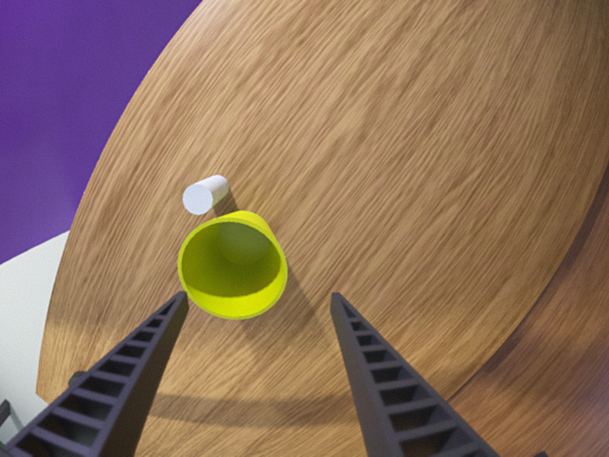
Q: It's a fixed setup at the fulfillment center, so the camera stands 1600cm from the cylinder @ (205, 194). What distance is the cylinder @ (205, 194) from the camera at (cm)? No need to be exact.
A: About 19cm, going by the photo. Is 1600cm a typo?
